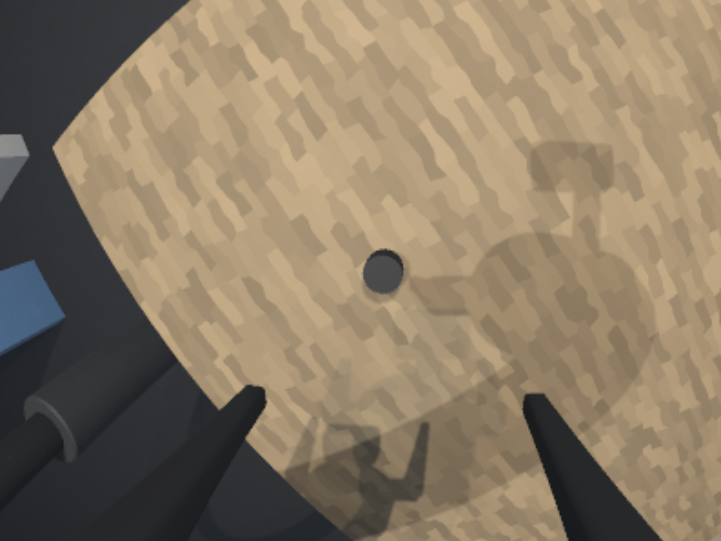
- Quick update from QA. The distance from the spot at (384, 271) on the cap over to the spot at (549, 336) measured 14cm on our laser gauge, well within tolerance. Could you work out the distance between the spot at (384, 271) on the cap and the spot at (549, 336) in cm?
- 14cm
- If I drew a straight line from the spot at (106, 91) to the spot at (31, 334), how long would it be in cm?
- 125.4cm
